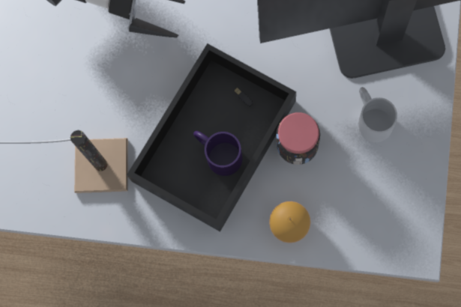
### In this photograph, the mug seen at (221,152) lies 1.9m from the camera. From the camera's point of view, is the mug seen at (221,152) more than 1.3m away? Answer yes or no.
yes

